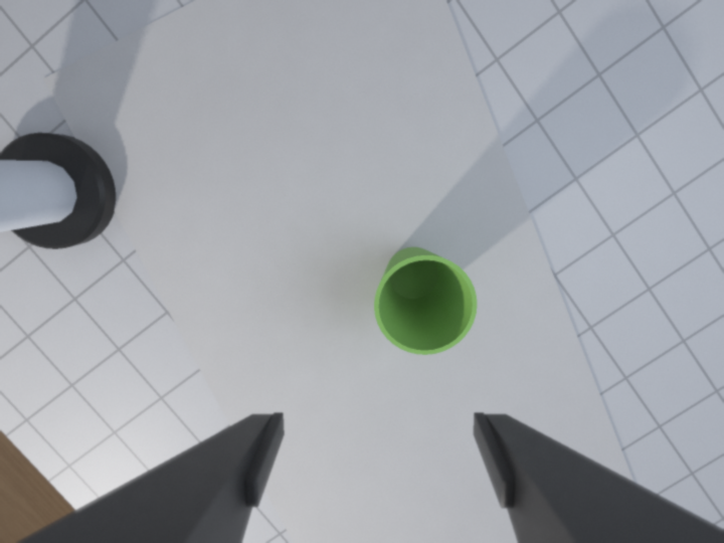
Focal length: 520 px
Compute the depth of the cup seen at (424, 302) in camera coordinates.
41.3 centimeters
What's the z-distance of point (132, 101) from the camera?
40.3 centimeters
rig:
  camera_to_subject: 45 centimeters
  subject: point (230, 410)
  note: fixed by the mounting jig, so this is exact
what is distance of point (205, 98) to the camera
39.9 centimeters
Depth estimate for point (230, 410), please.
45 centimeters
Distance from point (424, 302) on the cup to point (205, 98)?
23.3 centimeters
